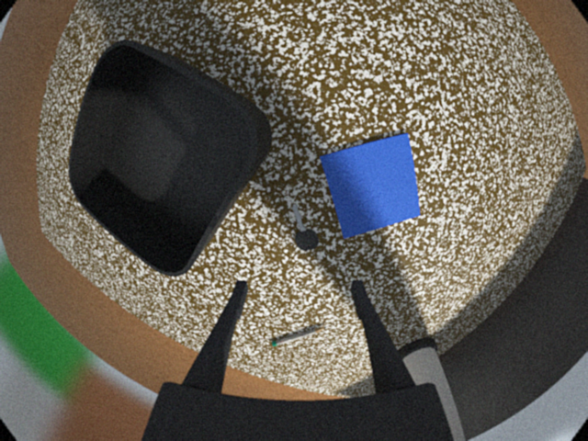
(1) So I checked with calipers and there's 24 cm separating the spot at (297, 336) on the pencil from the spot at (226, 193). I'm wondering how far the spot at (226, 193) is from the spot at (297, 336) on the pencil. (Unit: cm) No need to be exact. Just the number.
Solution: 24
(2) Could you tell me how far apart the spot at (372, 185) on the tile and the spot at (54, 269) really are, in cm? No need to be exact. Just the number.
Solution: 294
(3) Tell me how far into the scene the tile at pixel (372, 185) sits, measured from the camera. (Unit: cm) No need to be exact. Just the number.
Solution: 21
